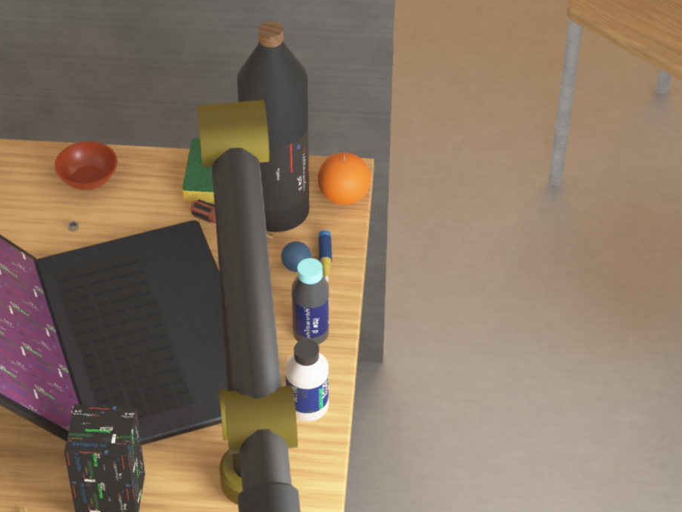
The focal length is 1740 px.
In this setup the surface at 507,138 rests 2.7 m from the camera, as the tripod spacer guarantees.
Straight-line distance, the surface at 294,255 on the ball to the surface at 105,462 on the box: 0.3 m.
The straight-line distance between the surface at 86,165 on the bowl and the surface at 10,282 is 0.2 m.
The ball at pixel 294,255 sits 1.6 m from the camera.
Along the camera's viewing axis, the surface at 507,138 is 2.7 m out.
